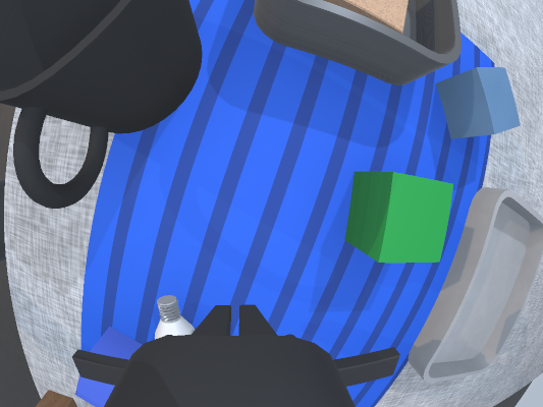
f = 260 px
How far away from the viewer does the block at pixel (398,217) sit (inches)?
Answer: Approx. 4.2 inches.
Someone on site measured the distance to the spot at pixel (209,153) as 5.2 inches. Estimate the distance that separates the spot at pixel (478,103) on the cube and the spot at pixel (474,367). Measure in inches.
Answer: Approx. 9.6 inches.
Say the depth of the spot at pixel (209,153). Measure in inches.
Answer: 5.2 inches.
